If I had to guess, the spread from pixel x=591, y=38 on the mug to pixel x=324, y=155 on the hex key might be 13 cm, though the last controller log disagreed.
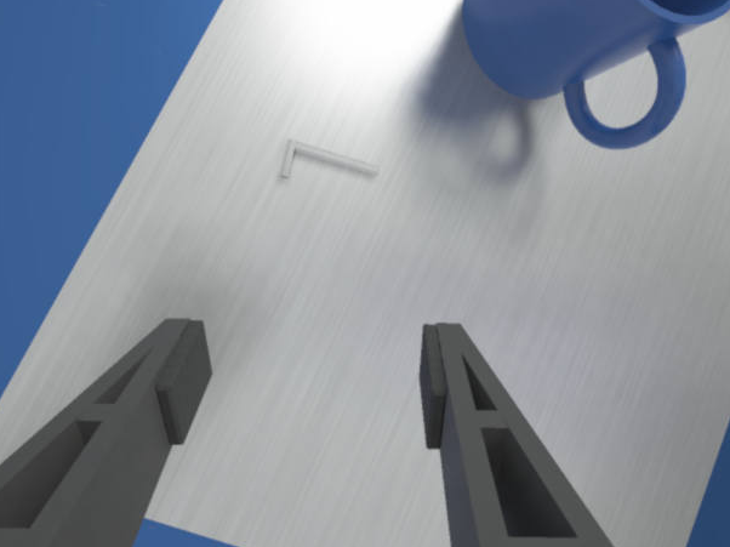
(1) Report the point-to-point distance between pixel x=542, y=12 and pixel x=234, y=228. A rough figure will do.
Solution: 15 cm.
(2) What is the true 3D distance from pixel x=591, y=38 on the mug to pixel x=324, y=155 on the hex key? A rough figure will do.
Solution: 12 cm.
